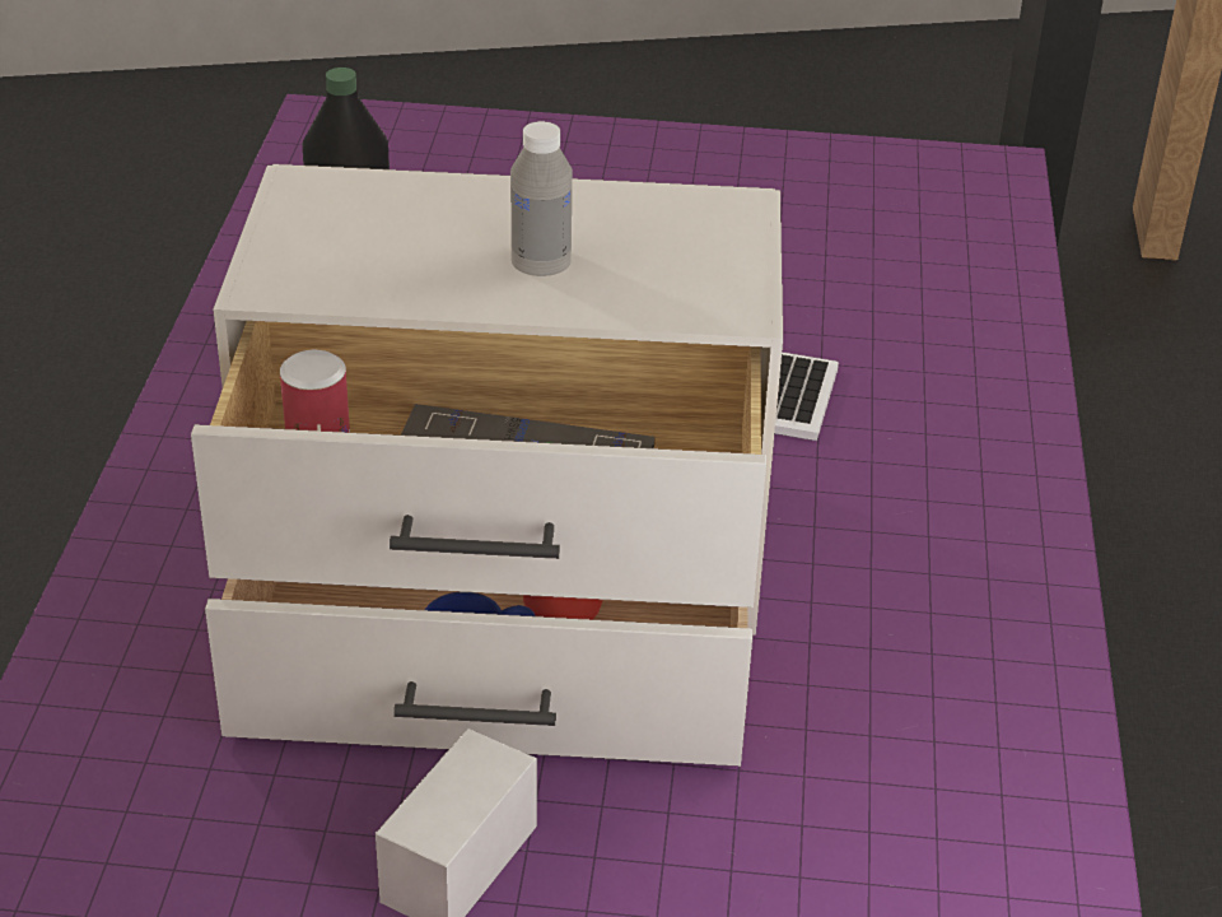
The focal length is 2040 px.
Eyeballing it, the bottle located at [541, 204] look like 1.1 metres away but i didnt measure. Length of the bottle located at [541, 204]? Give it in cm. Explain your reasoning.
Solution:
Depth ≈ 169.4 cm
Opposite edges: (541, 122), (541, 275)
Apparent size = 275 − 122 = 153 px
Actual size = depth × apparent size ÷ focal length = 169.4 × 153 ÷ 2040 = 12.7 cm
